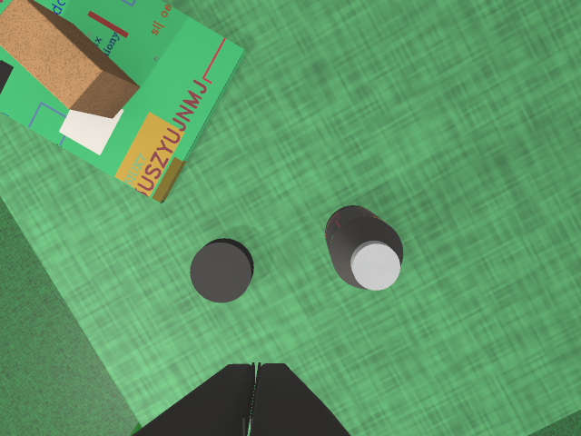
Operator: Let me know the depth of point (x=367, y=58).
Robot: 45.2 cm
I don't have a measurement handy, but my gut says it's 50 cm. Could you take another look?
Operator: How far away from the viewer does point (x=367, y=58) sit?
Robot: 45.2 cm
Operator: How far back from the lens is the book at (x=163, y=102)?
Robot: 44.7 cm
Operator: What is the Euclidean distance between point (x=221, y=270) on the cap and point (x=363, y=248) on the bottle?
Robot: 17.2 cm
